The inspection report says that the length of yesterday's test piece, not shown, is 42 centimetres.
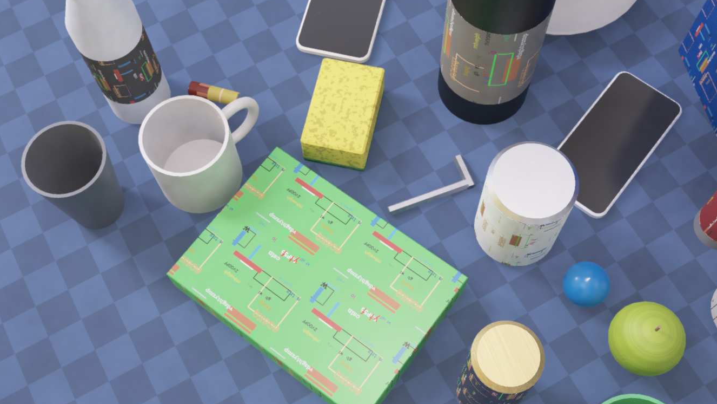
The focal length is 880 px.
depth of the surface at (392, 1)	91.3 centimetres.
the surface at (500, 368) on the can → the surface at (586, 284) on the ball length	16 centimetres.
